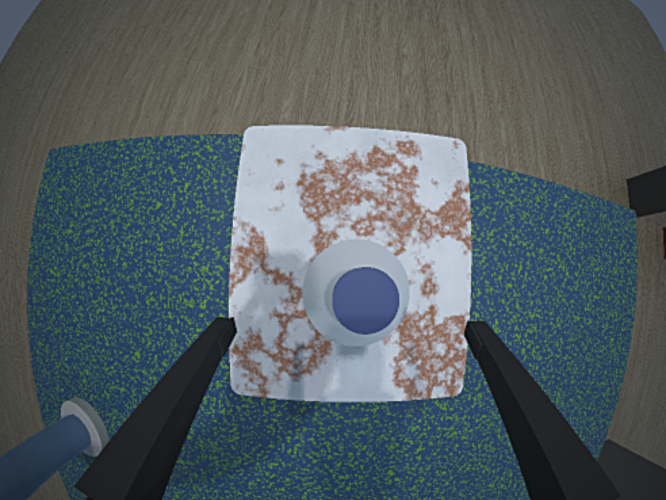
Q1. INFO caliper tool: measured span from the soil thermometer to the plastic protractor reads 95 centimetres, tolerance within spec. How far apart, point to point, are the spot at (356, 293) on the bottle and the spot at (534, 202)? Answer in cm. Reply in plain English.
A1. The straight-line distance between the spot at (356, 293) on the bottle and the spot at (534, 202) is 29.4 centimetres.

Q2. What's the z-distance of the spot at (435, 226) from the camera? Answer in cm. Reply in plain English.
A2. The distance between the lens and the spot at (435, 226) is 28.3 centimetres.

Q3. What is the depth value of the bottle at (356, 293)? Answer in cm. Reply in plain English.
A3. The depth of the bottle at (356, 293) is 12.5 centimetres.

